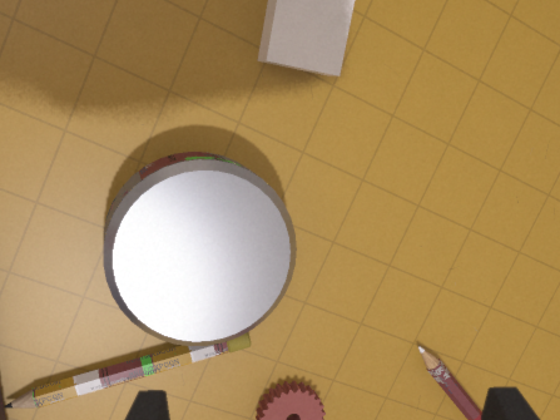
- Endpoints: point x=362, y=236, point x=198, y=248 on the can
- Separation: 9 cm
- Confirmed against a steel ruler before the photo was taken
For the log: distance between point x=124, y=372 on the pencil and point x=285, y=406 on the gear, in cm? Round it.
Approx. 8 cm
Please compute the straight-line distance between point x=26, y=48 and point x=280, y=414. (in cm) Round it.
Approx. 20 cm
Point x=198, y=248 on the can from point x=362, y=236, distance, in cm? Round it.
9 cm
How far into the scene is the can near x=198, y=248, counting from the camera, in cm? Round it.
Approx. 27 cm
